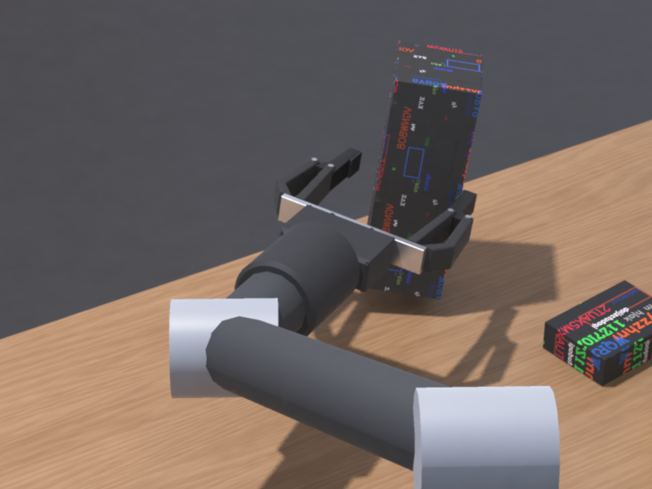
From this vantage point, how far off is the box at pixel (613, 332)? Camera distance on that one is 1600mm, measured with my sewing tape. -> 1600mm
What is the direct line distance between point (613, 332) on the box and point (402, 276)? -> 179mm
